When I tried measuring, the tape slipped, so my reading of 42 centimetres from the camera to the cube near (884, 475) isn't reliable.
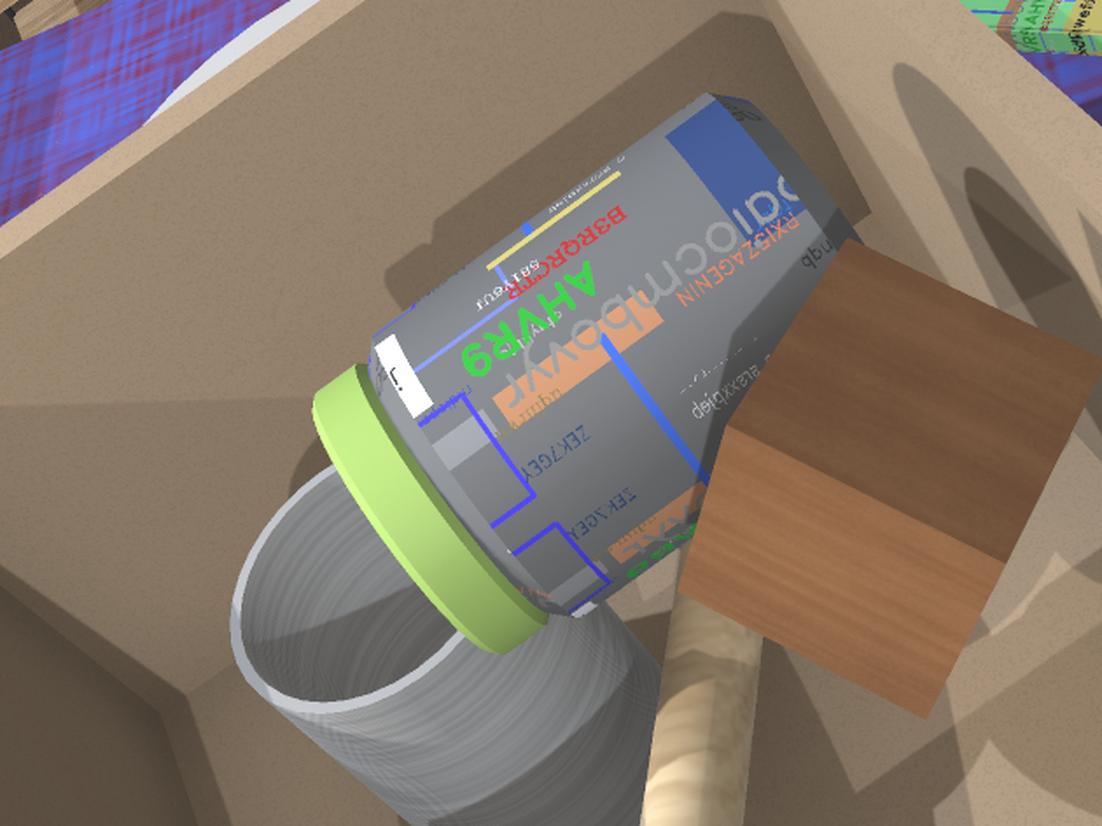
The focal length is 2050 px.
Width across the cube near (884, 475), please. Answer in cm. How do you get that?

Depth ~ 35.0 cm
Edges: (741, 403), (1016, 540)
Apparent size = sqrt((1016 - 741)**2 + (540 - 403)**2) = 307 px
True size = depth * apparent size / focal length = 35.0 * 307 / 2050 = 5.2 cm
